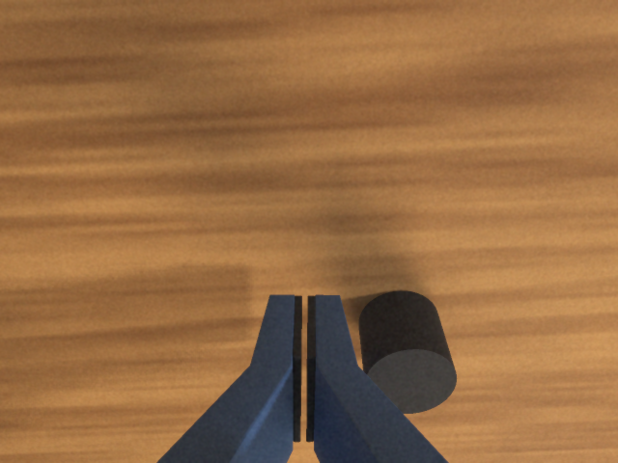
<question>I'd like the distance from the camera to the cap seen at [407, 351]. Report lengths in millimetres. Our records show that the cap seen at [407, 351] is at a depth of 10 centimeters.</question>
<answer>100 mm</answer>
